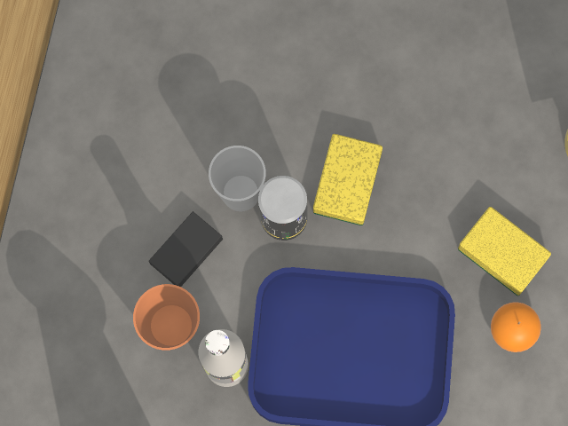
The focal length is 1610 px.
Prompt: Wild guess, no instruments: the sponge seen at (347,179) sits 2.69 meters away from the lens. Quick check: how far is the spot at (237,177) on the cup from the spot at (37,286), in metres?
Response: Around 0.32 meters

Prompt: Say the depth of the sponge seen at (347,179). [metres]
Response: Around 2.26 meters

